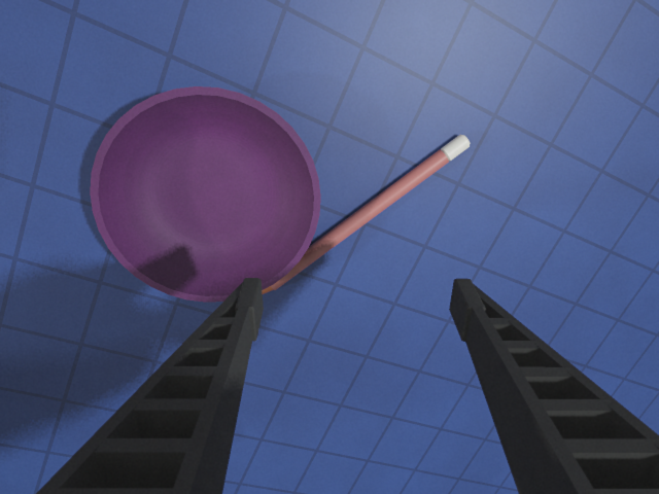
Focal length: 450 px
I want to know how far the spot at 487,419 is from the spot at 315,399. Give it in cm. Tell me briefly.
11.9cm or so.
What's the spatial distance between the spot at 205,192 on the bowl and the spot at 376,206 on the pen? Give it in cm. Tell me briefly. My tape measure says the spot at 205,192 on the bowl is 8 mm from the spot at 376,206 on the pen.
It looks closer to 8cm, so I'd double-check that 8 mm.
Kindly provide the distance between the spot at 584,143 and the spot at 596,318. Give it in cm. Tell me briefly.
My estimate is 11.4cm.
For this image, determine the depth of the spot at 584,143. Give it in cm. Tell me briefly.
Looks like 23.2cm.
